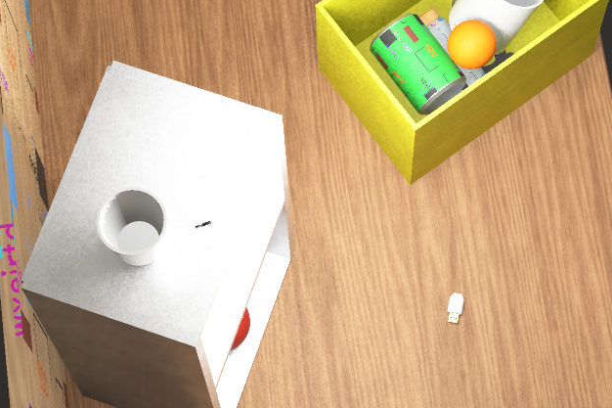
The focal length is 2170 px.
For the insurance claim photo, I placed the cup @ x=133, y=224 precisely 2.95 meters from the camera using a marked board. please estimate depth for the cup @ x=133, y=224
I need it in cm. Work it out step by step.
Depth ≈ 295.0 cm (from the question)
So the depth is 295.0 cm.
